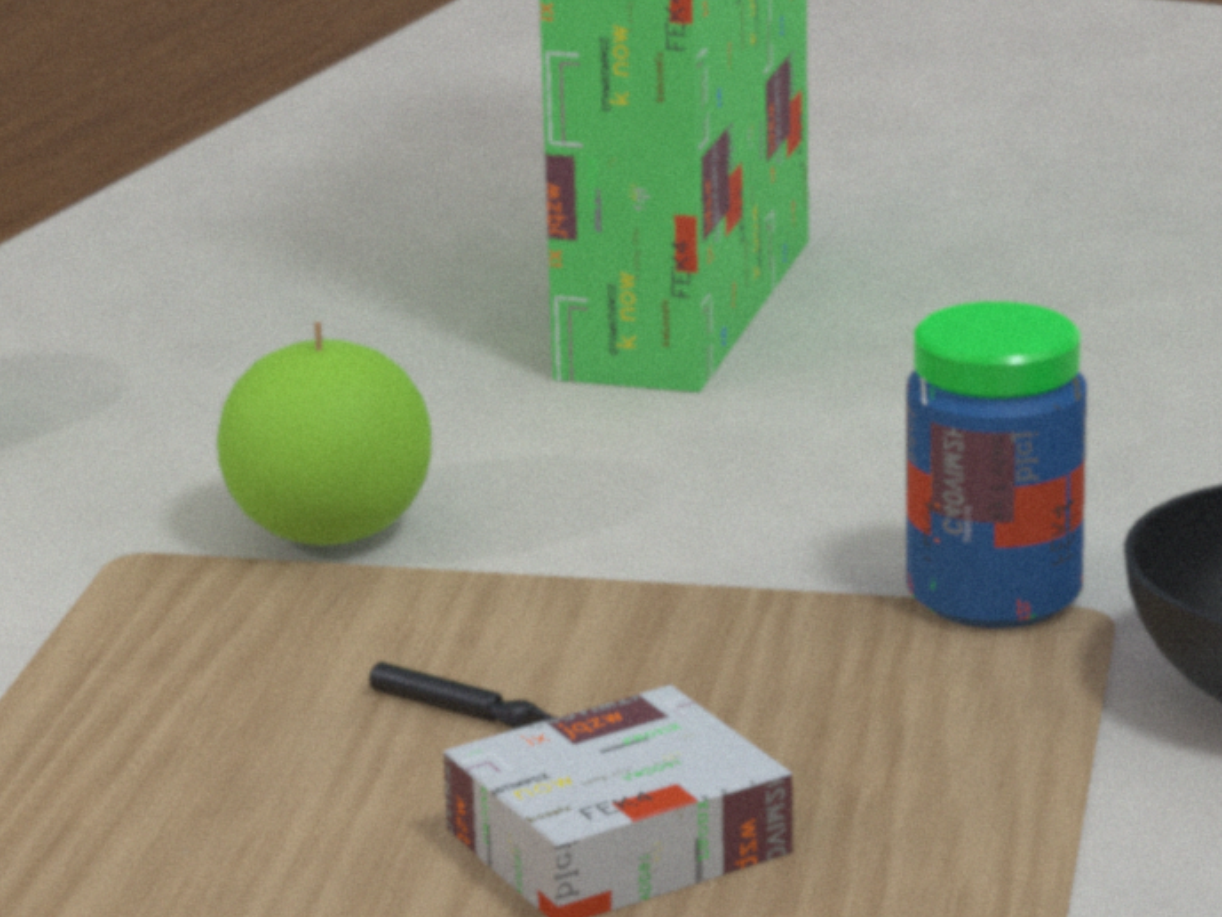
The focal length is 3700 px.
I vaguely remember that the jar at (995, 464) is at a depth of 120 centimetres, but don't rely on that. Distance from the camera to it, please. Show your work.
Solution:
Real size ~ 11.1 cm
Edge pixels: (996, 301), (996, 628)
Size in pixels = 628 - 301 = 327 px
Distance = focal length * real size / size in pixels = 3700 * 11.1 / 327 = 125.6 cm
